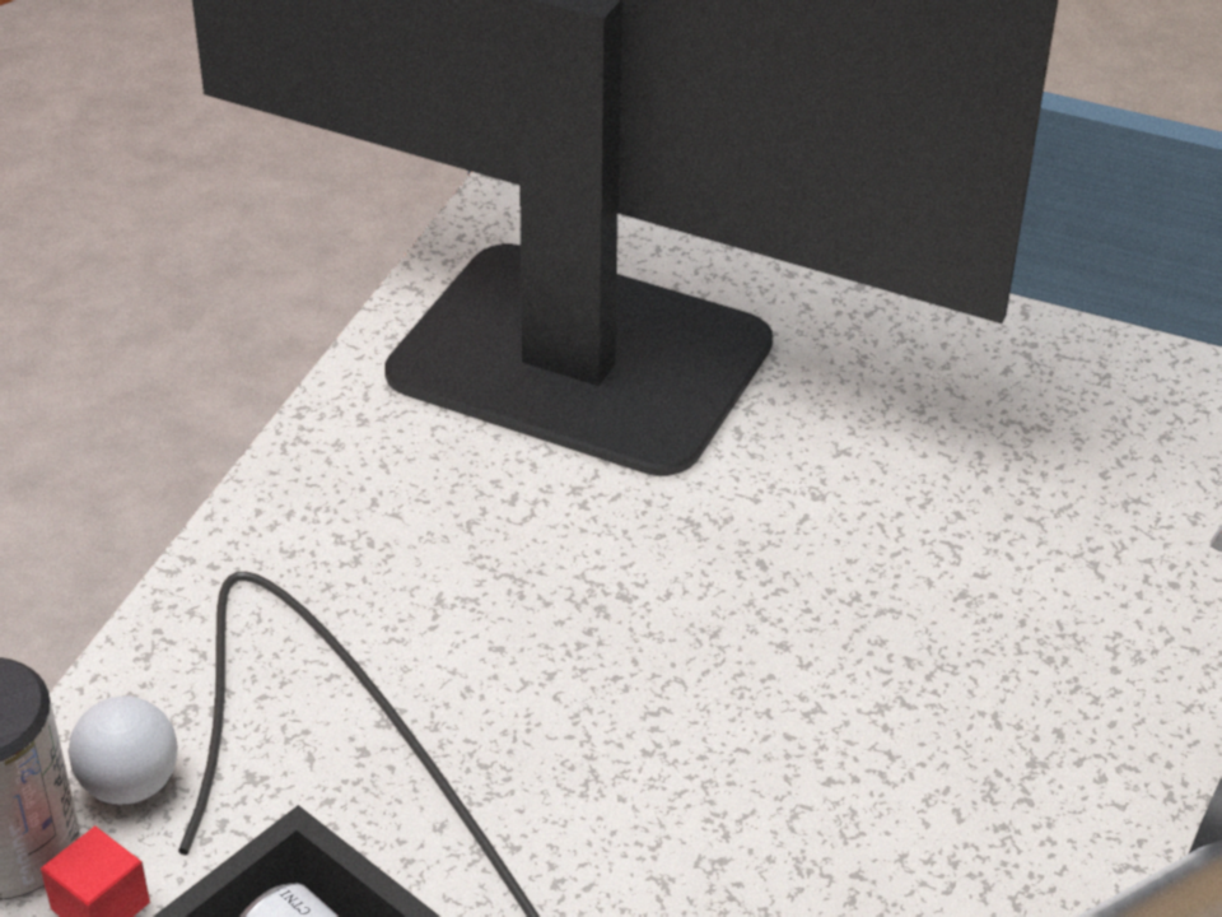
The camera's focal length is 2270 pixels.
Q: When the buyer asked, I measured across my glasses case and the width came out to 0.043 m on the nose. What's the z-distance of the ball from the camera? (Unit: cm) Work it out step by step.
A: Physical size: about 5.5 cm
Opposite edges: (69, 749), (177, 749)
Apparent size = 177 - 69 = 108 px
Depth = focal length * physical size / apparent size = 2270 * 5.5 / 108 = 115.6 cm
